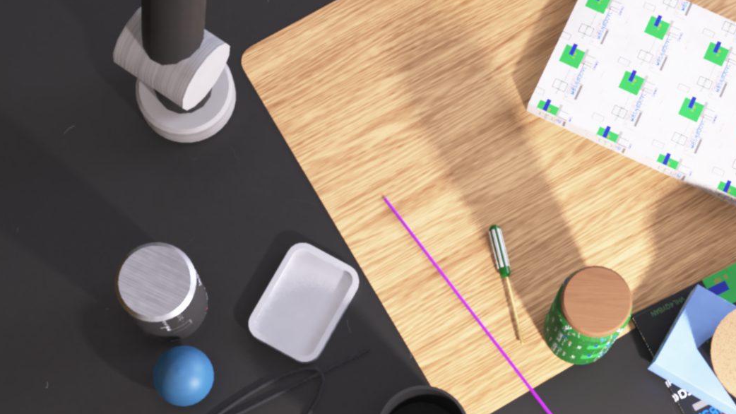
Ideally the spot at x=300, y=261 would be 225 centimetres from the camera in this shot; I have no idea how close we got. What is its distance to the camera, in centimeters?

Around 163 centimetres.

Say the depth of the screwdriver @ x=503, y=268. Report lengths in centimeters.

Maybe 162 centimetres.

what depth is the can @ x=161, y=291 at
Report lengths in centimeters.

Close to 151 centimetres.

